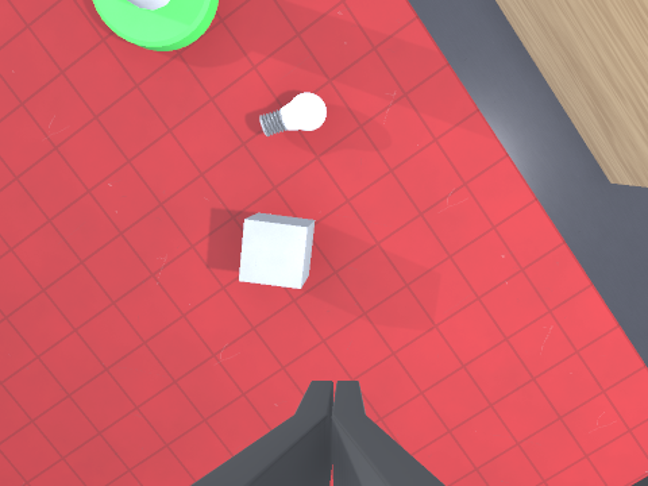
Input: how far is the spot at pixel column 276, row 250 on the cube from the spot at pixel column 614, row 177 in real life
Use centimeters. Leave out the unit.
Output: 105.7
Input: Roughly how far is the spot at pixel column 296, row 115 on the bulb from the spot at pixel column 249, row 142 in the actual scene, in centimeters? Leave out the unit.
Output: 5.2
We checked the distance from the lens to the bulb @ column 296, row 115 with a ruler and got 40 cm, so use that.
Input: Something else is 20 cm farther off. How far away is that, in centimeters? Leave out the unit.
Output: 60
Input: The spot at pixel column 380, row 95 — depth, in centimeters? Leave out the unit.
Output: 41.6
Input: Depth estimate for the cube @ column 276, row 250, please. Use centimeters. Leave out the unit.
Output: 39.7
